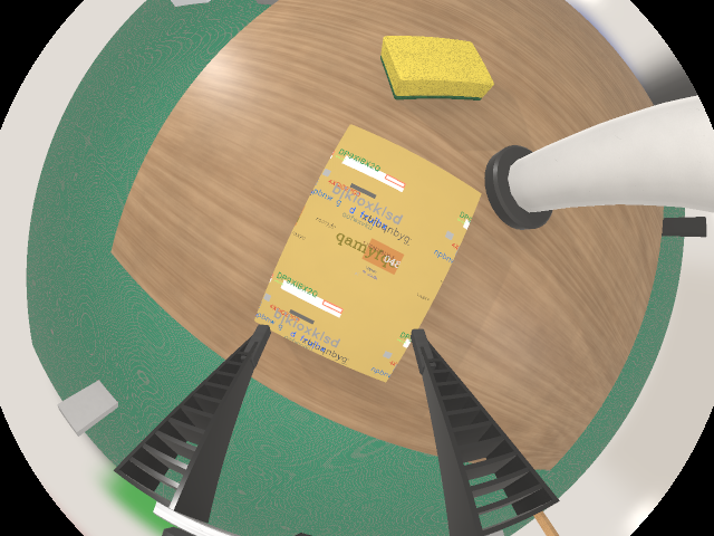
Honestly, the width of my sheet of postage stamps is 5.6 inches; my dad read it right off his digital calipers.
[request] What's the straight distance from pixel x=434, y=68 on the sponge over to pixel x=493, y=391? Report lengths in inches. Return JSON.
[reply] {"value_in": 13.9}
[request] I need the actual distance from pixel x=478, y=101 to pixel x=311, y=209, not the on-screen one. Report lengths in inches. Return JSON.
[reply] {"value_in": 8.8}
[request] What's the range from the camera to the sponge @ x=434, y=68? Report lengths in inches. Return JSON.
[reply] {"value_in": 6.3}
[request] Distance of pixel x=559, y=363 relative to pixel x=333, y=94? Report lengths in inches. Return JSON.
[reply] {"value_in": 17.1}
